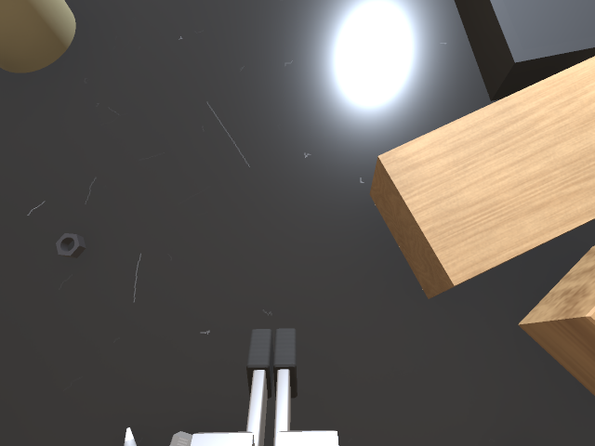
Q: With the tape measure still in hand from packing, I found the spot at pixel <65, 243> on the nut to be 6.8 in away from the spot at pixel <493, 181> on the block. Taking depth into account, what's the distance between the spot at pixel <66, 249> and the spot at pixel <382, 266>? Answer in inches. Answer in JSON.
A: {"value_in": 5.4}
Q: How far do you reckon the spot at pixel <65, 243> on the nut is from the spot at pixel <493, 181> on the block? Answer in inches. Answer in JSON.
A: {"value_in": 6.8}
